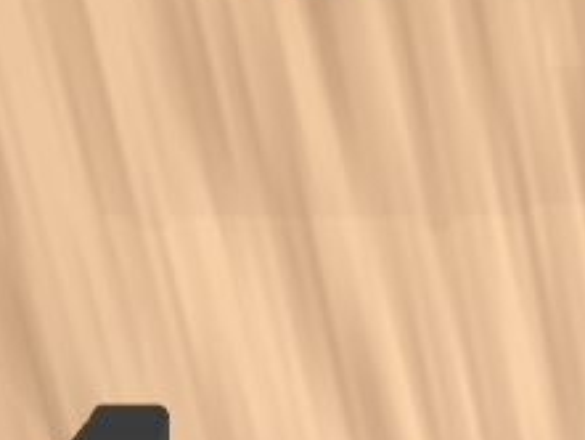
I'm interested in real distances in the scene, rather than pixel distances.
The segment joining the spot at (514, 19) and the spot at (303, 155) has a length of 1.2 inches.
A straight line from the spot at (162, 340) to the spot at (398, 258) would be 1.3 inches long.
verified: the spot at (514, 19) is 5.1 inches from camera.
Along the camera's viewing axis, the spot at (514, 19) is 5.1 inches out.
